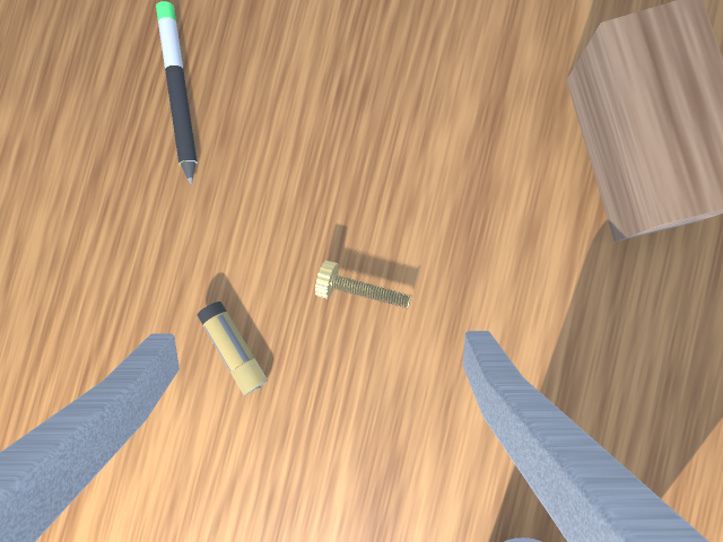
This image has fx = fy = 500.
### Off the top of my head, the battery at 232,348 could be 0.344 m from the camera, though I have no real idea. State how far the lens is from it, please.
about 0.257 m

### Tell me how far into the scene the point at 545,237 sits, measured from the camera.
about 0.253 m

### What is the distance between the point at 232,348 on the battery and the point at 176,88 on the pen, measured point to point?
about 0.148 m

